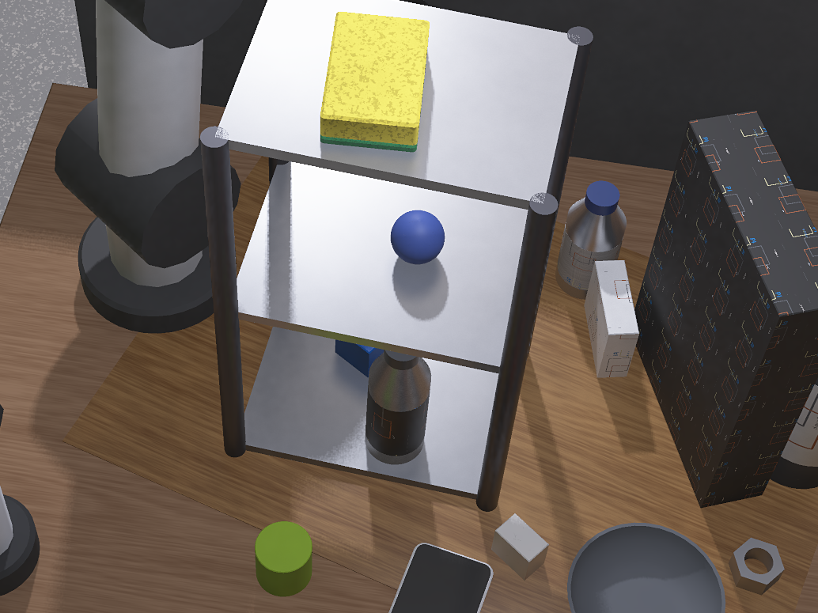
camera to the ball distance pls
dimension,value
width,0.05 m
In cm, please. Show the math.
Physical span = 5.0 cm (as stated)
Edges: (391, 237), (444, 237)
Span in pixels = 444 - 391 = 53 px
Focal length ~ 1610 px
Distance = focal length * physical span / span in pixels = 1610 * 5.0 / 53 = 151.9 cm
